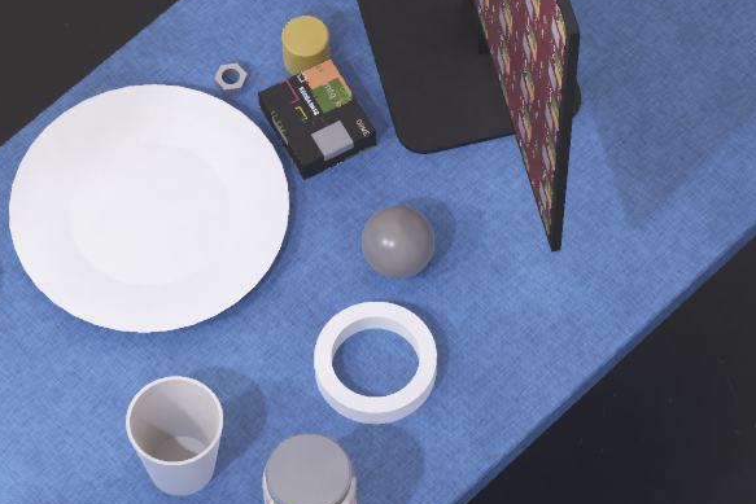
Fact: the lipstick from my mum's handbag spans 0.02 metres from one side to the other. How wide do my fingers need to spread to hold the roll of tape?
approx. 0.1 metres

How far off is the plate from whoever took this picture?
approx. 2.87 metres

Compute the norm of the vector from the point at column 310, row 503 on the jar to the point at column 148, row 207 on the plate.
approx. 0.39 metres

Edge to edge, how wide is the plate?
approx. 0.24 metres

